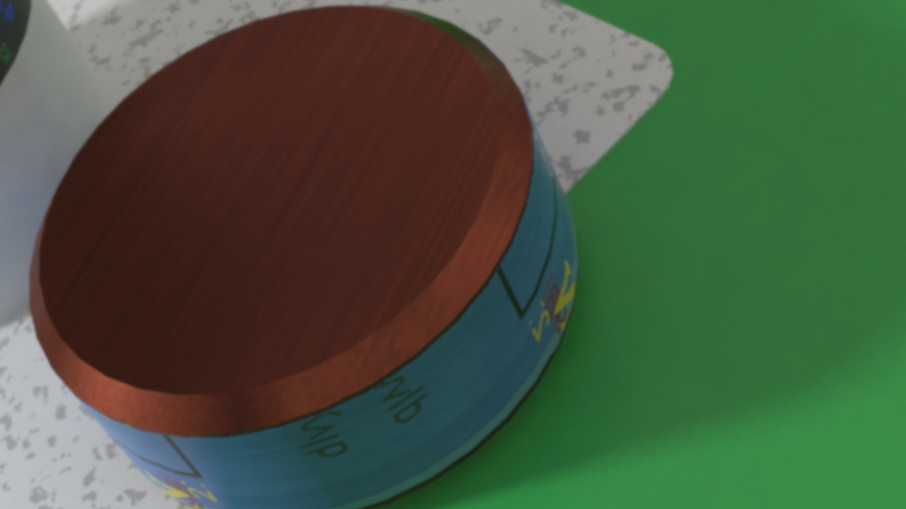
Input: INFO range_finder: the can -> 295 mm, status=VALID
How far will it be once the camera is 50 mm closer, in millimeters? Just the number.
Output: 245
